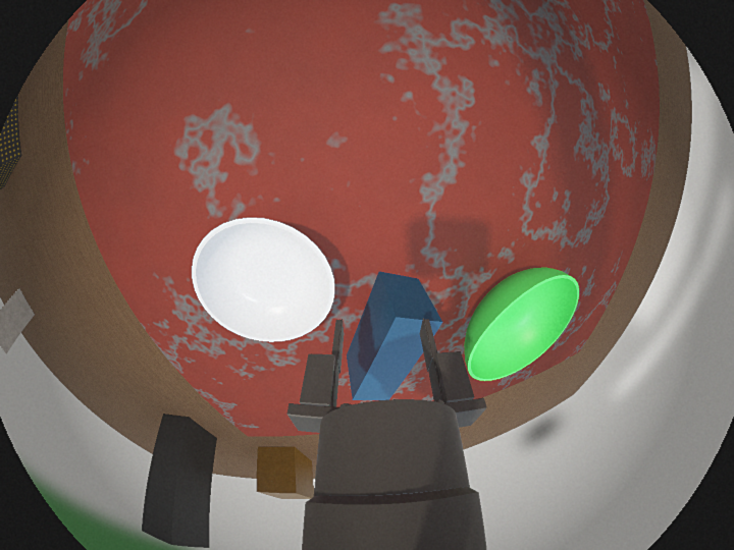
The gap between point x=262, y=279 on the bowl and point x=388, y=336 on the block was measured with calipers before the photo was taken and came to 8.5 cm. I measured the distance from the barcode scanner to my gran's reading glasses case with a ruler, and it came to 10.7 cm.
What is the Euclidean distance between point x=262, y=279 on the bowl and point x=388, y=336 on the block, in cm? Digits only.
8.5

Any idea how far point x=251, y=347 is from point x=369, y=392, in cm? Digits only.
10.2

